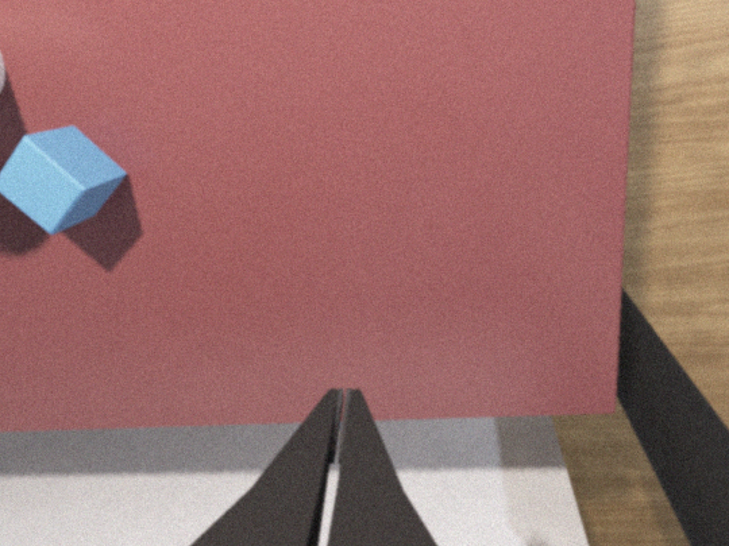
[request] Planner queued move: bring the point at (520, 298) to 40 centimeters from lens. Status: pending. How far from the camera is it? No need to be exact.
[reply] 35 centimeters
